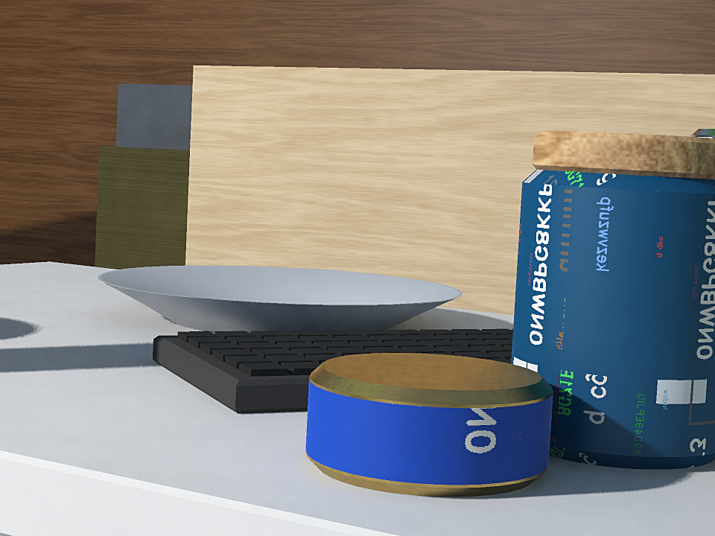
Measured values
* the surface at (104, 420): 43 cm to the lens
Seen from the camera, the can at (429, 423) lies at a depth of 35 cm.
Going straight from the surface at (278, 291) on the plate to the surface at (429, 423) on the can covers 42 cm.
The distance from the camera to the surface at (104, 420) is 43 cm.
